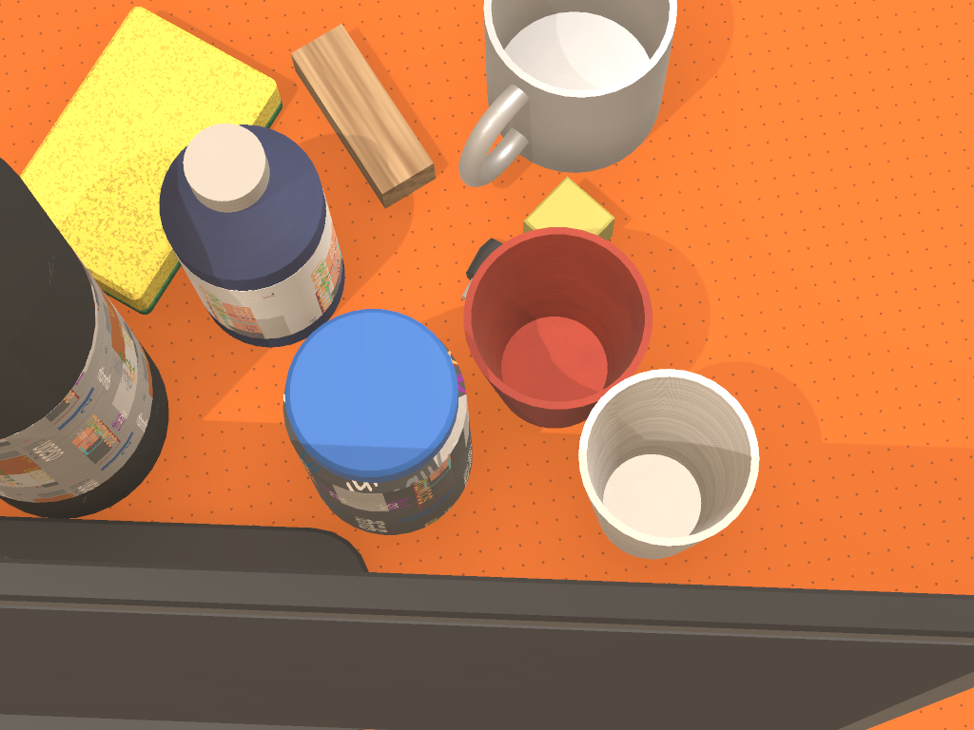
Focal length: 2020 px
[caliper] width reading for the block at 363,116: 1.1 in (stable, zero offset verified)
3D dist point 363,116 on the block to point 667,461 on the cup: 7.7 in.
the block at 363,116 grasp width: 1.1 in.
